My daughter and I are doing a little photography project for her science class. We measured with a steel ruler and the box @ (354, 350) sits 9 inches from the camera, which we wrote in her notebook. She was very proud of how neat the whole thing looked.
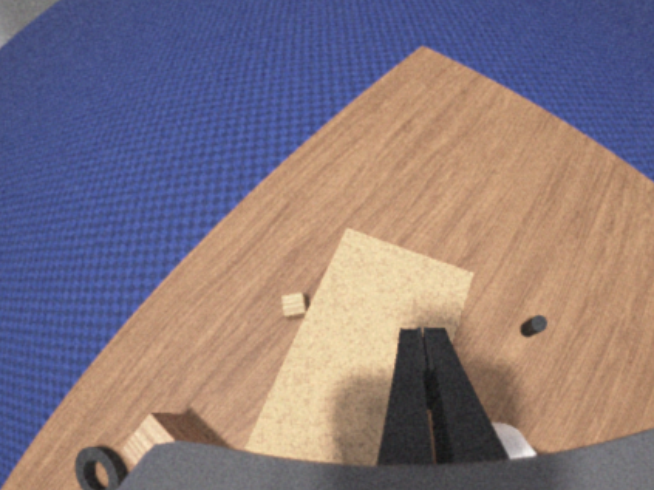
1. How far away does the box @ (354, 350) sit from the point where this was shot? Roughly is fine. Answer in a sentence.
The camera is 9 inches from the box @ (354, 350).
